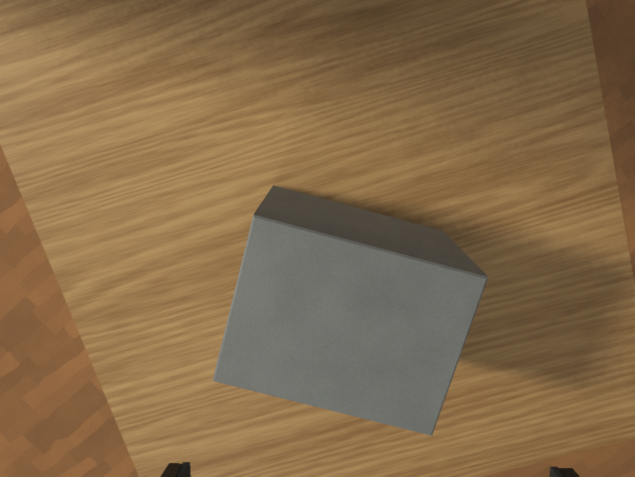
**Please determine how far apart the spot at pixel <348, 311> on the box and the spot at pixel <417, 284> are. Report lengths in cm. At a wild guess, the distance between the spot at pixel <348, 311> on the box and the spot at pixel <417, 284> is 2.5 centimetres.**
2.8

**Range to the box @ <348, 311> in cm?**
21.2

